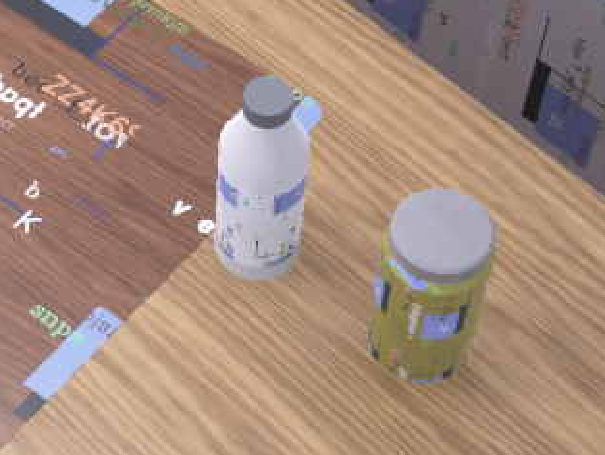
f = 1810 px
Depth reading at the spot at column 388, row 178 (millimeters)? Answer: 1241 millimeters
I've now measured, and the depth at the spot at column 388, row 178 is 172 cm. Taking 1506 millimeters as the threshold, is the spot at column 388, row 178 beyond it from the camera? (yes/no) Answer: Yes
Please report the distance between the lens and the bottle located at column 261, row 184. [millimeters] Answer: 1525 millimeters
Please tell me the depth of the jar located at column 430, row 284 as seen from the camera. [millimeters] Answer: 1468 millimeters
